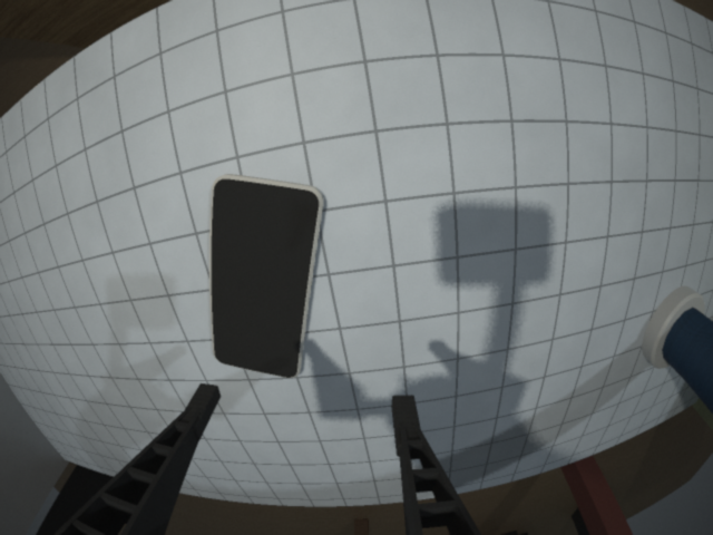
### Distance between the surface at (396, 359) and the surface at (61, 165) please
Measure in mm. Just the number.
308

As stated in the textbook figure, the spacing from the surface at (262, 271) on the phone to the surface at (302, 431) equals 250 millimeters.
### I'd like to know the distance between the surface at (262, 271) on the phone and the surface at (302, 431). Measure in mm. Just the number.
250

